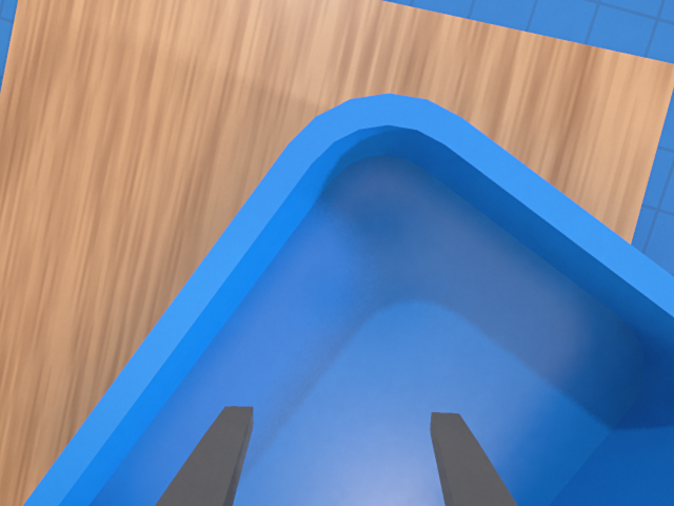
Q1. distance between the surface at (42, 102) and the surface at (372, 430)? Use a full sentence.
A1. Taking depth into account, the surface at (42, 102) and the surface at (372, 430) are 174 mm apart.

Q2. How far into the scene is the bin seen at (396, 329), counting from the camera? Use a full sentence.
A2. Measured from the camera, the bin seen at (396, 329) is 211 mm away.

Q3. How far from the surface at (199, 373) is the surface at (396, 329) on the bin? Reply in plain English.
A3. Straight-line distance, the surface at (396, 329) on the bin to the surface at (199, 373): 75 mm.

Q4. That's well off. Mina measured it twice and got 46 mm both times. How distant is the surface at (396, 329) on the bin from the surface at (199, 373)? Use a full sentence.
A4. The straight-line distance between the surface at (396, 329) on the bin and the surface at (199, 373) is 46 mm.

